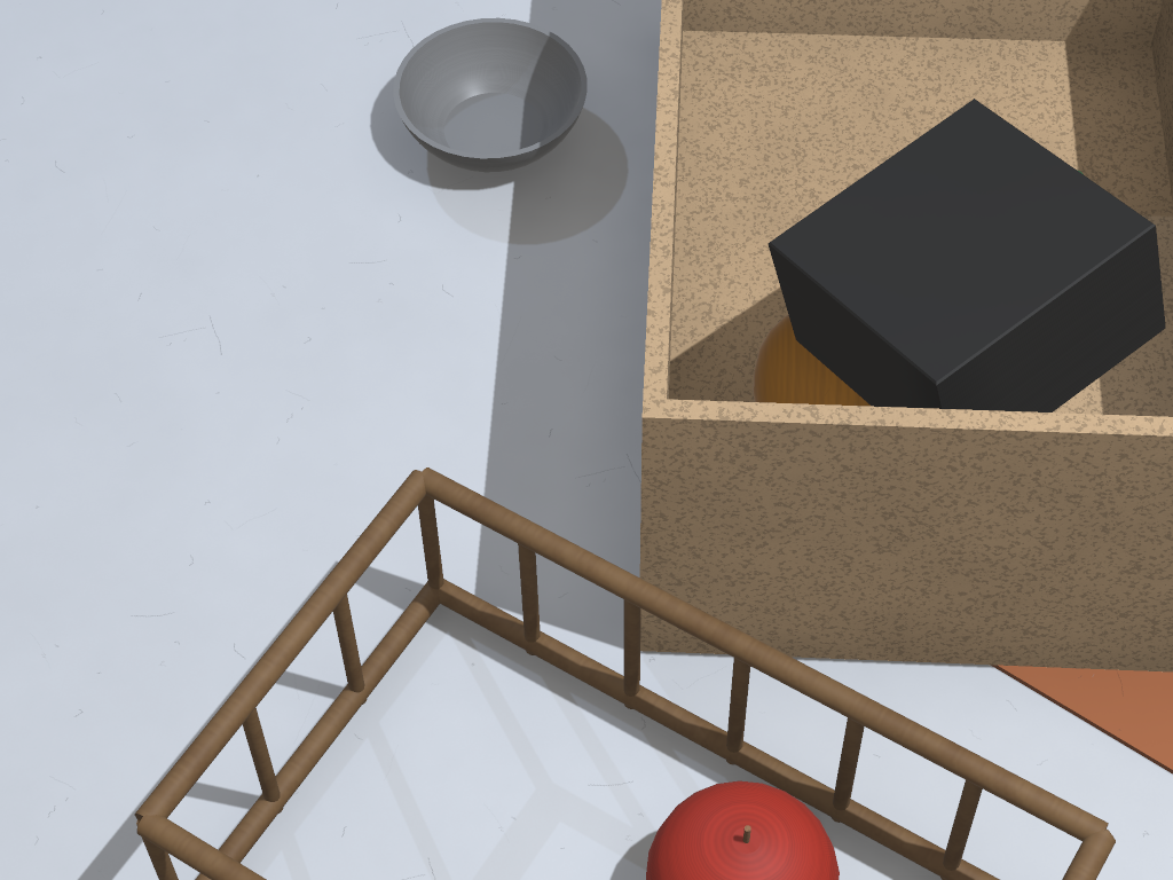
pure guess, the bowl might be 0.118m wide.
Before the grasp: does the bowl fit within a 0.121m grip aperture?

Yes.

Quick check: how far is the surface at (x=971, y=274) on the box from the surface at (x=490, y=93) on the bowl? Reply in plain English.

Going straight from the surface at (x=971, y=274) on the box to the surface at (x=490, y=93) on the bowl covers 0.356m.

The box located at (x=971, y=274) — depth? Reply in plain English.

Measured from the camera, the box located at (x=971, y=274) is 0.859m away.

